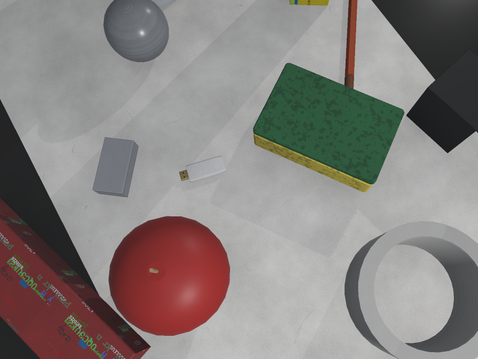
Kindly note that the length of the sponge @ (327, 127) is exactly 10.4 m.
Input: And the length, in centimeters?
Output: 10.4 m can't be right. It looks like about 10.4 cm.
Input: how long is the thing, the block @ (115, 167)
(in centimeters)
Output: 4.8 cm
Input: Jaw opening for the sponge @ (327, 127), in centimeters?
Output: 7.3 cm
